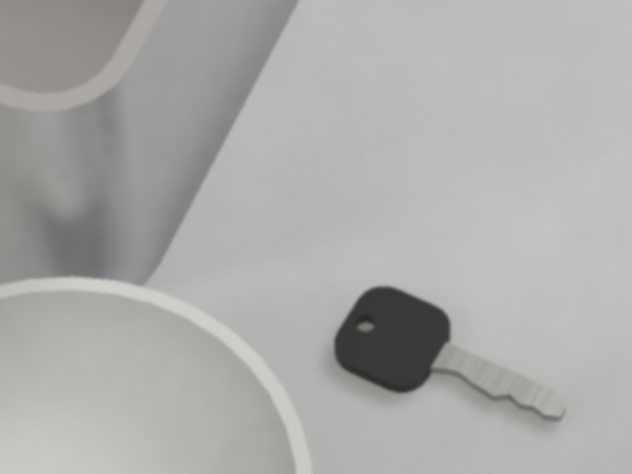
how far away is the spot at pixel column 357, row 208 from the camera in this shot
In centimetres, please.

approx. 58.6 cm

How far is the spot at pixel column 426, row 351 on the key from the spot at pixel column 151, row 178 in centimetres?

approx. 6.6 cm

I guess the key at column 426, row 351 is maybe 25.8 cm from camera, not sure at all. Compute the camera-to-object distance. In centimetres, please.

approx. 56.2 cm

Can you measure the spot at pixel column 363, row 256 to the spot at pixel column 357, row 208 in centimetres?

approx. 1.2 cm

